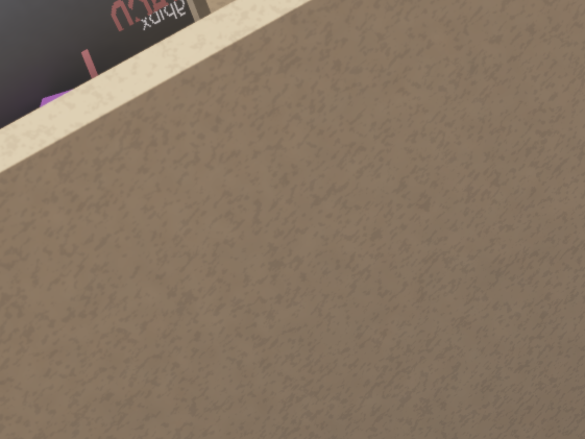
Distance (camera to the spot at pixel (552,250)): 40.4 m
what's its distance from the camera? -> 40.4 m can't be right. It looks like about 40.4 cm.
